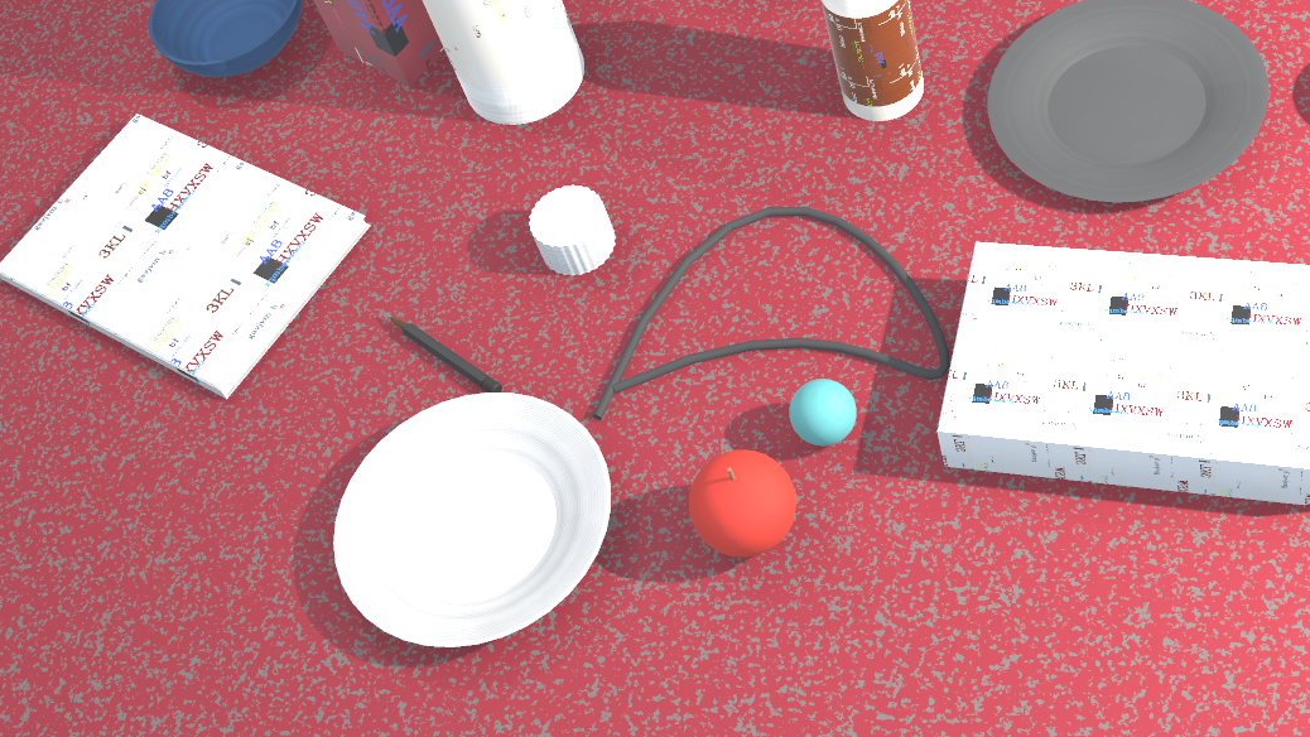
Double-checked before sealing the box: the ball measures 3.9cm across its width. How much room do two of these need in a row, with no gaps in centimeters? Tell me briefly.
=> That comes to 7.8cm.
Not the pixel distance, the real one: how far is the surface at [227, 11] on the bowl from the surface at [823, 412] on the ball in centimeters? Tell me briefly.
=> 62.9cm
